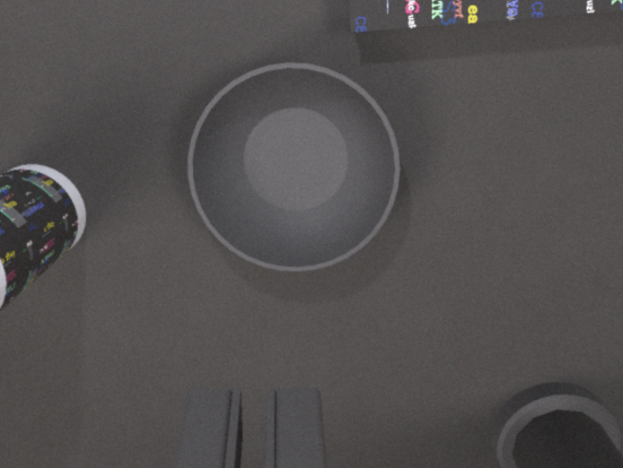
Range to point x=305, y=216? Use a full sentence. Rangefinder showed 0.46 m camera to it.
The camera depth at point x=305, y=216 is 0.46 m.
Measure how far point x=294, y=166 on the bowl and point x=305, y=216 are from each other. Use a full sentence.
Going straight from point x=294, y=166 on the bowl to point x=305, y=216 covers 0.037 m.
